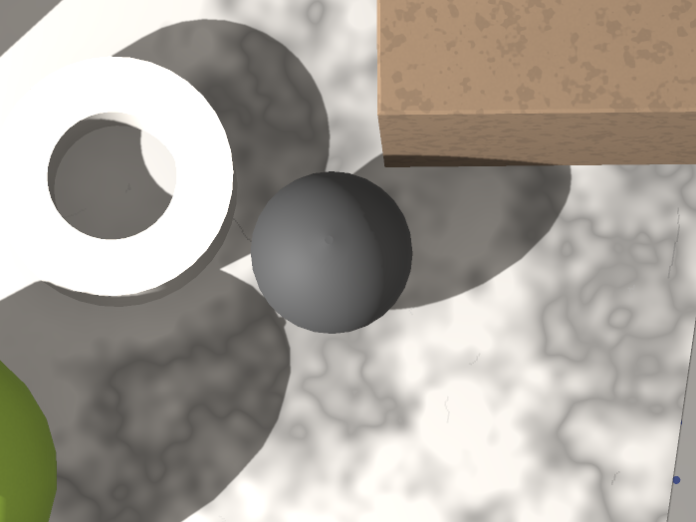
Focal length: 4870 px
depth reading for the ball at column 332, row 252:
1177 mm
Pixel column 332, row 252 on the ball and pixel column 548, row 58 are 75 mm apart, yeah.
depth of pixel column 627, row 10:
1154 mm
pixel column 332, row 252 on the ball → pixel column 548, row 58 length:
75 mm
